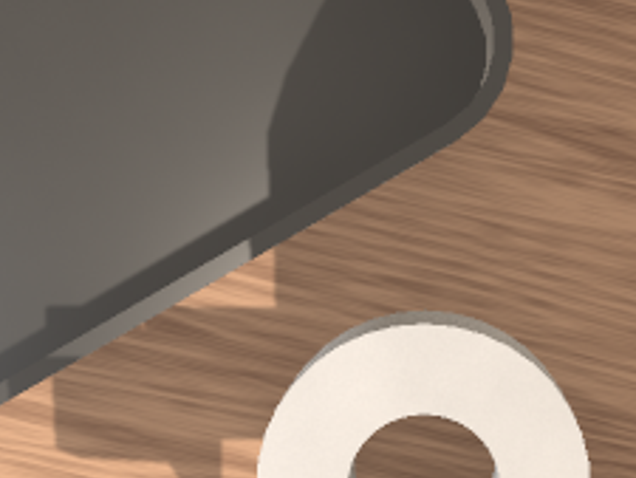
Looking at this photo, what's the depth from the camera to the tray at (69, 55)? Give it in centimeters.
23 cm
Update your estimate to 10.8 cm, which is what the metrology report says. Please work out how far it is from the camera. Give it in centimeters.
10.8 cm
